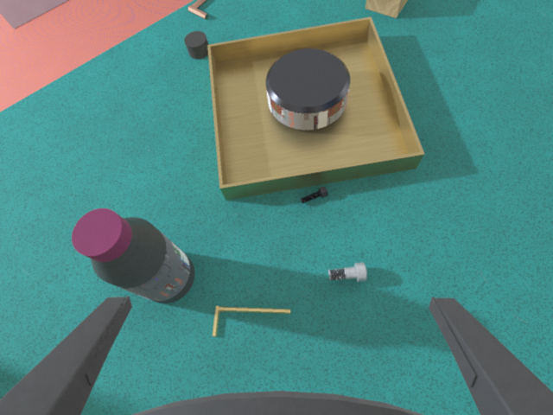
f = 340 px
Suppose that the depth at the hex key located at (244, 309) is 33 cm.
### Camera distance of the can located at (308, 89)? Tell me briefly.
38 cm from the camera.

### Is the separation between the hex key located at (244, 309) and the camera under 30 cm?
no

